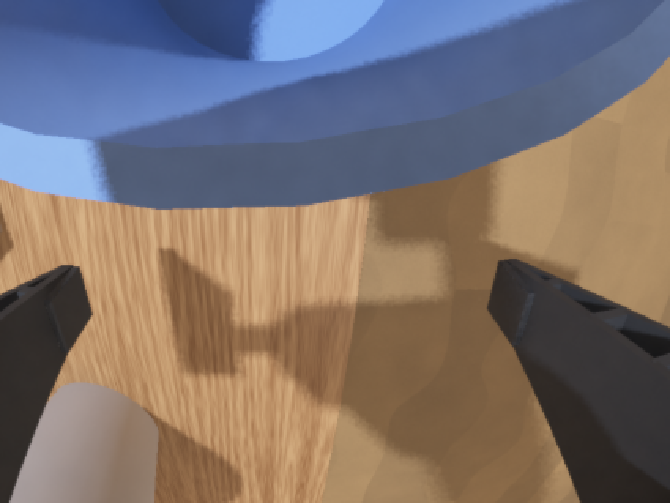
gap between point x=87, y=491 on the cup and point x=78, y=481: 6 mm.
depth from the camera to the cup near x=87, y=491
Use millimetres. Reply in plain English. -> The distance from the camera to the cup near x=87, y=491 is 139 mm.
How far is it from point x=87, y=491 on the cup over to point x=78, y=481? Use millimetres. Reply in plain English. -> The Euclidean distance from point x=87, y=491 on the cup to point x=78, y=481 measures 6 mm.
